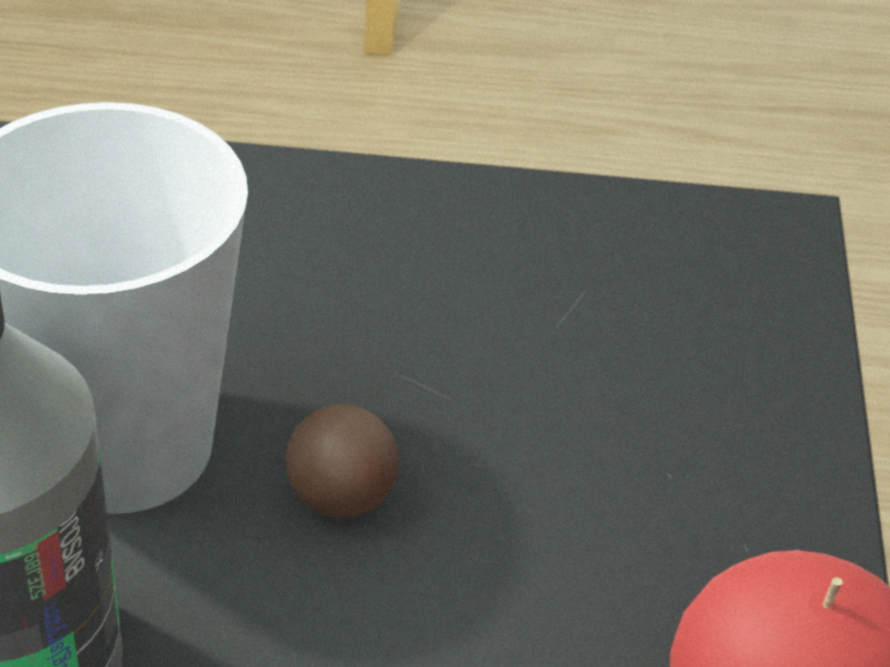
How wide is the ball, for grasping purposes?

approximately 3.6cm

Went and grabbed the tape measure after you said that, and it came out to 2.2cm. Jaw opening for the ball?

2.2cm

